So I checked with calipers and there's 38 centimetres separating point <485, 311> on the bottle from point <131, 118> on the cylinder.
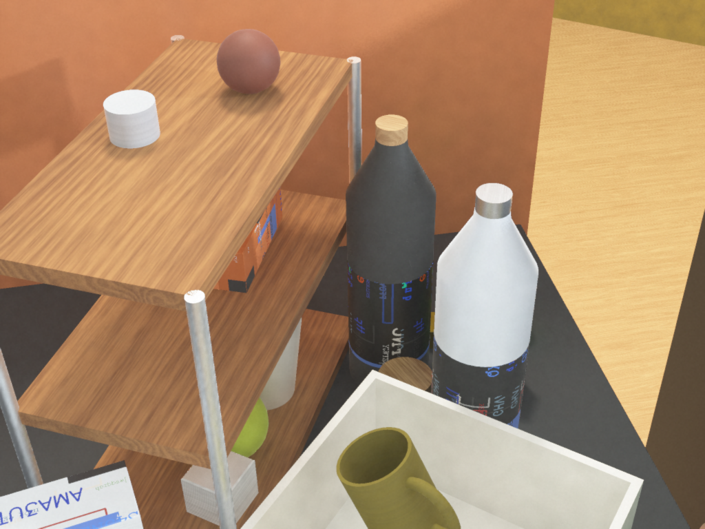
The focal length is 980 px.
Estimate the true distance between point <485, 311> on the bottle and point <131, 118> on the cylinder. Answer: 38 centimetres
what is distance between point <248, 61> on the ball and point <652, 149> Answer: 288.8 centimetres
